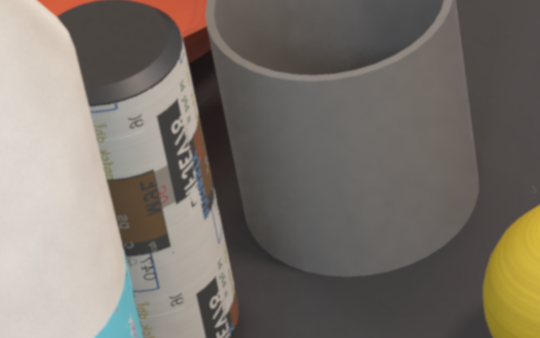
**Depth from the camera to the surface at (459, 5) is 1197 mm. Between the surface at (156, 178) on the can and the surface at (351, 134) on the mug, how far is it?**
81 mm

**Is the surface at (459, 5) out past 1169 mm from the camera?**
yep

